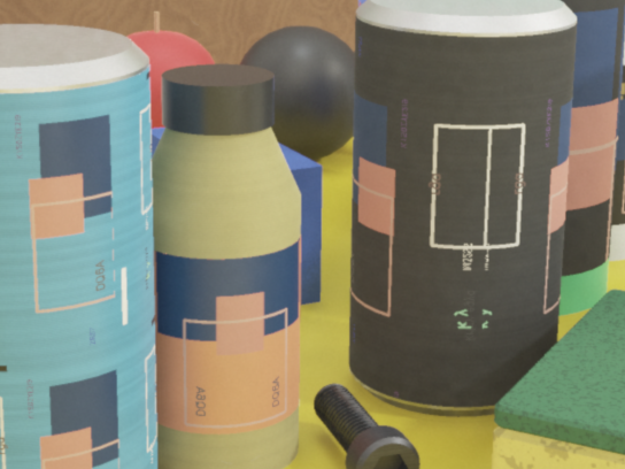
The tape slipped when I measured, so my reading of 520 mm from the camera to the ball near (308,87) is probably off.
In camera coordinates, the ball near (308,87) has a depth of 690 mm.
